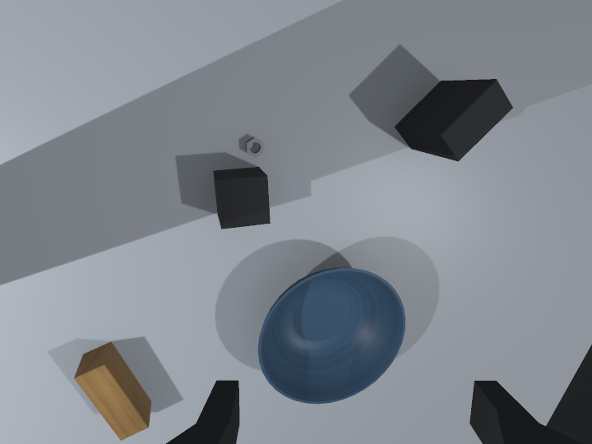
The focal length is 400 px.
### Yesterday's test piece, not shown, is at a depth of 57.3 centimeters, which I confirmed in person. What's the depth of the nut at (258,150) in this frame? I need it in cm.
38.1 centimeters

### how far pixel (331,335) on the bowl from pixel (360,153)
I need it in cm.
21.5 centimeters

